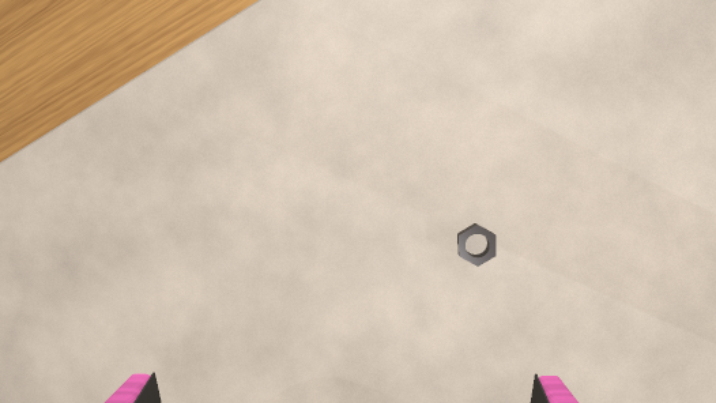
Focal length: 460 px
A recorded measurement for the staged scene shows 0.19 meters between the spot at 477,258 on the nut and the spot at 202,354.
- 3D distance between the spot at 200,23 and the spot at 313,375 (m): 1.26
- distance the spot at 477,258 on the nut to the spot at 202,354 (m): 0.19
